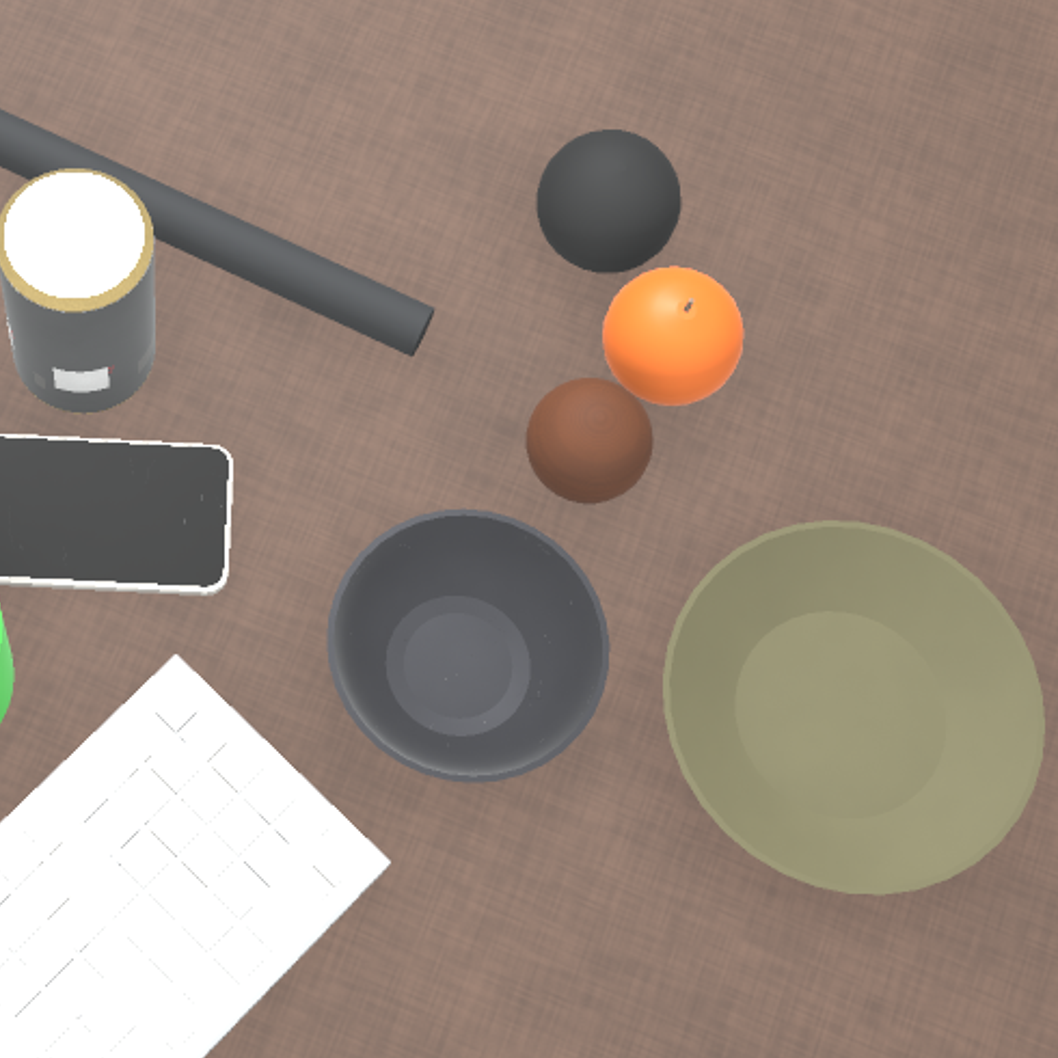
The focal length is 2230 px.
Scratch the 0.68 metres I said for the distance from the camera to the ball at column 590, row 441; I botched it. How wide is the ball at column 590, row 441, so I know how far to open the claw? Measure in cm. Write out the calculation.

Distance ≈ 98.1 cm
Opposite edges: (545, 484), (633, 396)
Size in pixels = √((633 - 545)² + (484 - 396)²) = 124 px
Physical size = distance · size in pixels / focal length = 98.1 · 124 / 2230 = 5.5 cm
